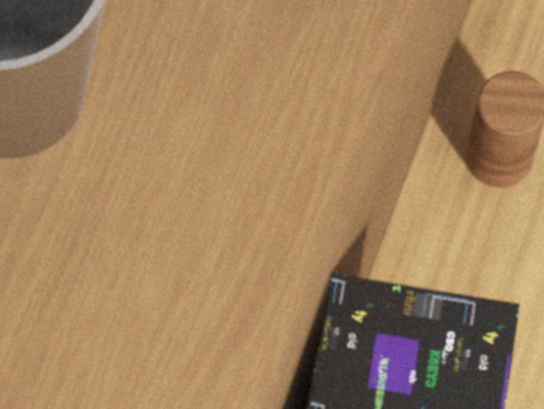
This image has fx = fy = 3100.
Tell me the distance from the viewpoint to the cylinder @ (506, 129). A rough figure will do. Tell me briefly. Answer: The cylinder @ (506, 129) is at a depth of 139 cm.
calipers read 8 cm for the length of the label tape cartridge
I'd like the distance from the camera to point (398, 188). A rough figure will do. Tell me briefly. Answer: Point (398, 188) is at a depth of 141 cm.
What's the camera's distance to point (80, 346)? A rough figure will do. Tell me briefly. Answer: Point (80, 346) sits 110 cm from the camera.
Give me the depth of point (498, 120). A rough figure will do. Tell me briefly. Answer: The camera is separated from point (498, 120) by 139 cm.
